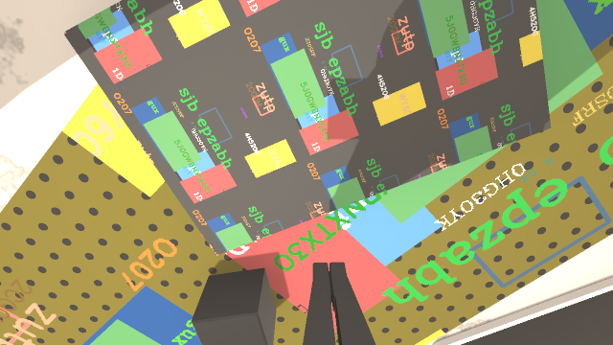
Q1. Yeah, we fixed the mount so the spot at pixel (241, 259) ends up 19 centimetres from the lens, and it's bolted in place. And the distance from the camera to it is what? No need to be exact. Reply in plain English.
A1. I'll go with the given 19 centimetres.

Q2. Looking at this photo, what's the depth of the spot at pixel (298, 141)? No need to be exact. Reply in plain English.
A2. It's 15 centimetres away.

